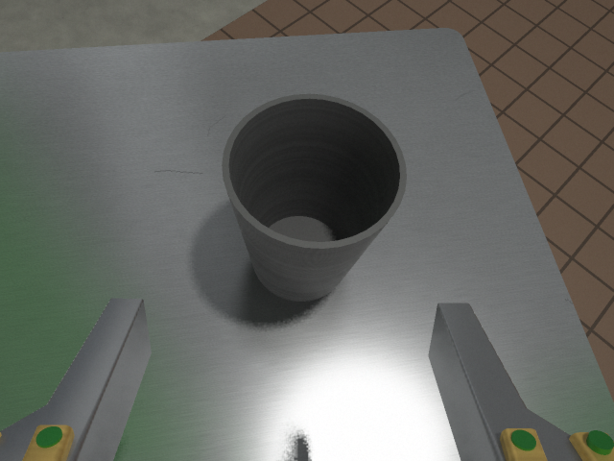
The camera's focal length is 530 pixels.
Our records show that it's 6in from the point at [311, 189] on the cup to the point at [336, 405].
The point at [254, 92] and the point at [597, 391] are 14in apart.
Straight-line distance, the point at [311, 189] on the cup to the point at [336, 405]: 6in.
